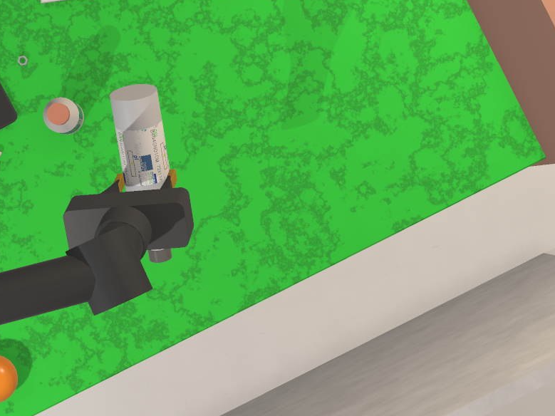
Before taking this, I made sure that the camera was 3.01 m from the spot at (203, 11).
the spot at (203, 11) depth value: 3.01 m
